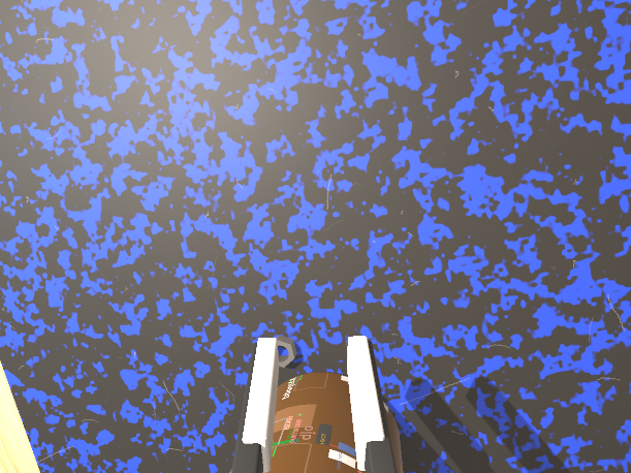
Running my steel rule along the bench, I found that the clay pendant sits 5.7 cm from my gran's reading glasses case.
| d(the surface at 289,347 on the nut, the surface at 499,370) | 10.2 cm |
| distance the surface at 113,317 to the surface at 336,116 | 15.8 cm |
